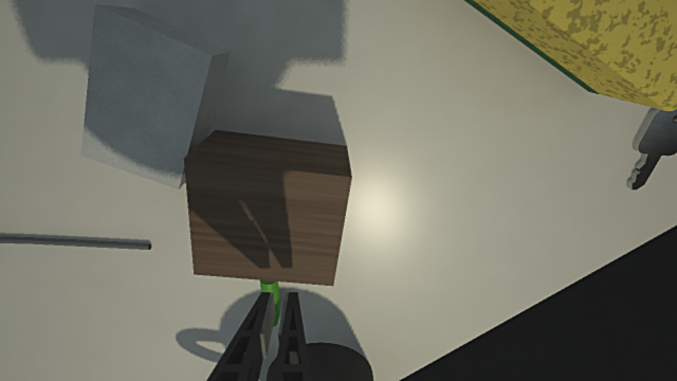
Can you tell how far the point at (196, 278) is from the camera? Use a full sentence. The distance from the camera to the point at (196, 278) is 17.7 centimetres.
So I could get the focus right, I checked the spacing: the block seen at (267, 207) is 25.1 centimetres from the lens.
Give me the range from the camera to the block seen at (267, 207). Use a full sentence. The camera depth at the block seen at (267, 207) is 25.1 centimetres.
